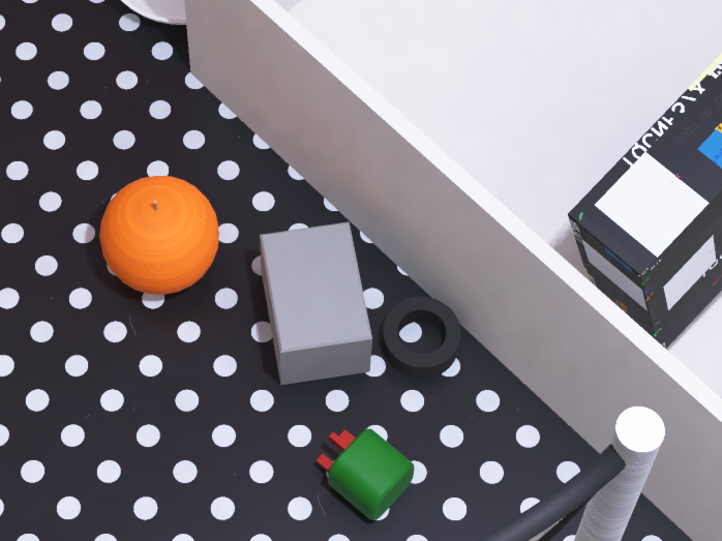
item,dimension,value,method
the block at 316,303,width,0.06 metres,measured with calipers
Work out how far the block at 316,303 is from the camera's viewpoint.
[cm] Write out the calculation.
Physical size = 6.0 cm, as given
Edges: (268, 311), (362, 294)
Size in the image = sqrt((362 - 268)^2 + (311 - 294)^2) = 96 px
Focal length ≈ 2040 px
Distance = focal length * physical size / size in the image = 2040 * 6.0 / 96 = 127.5 cm
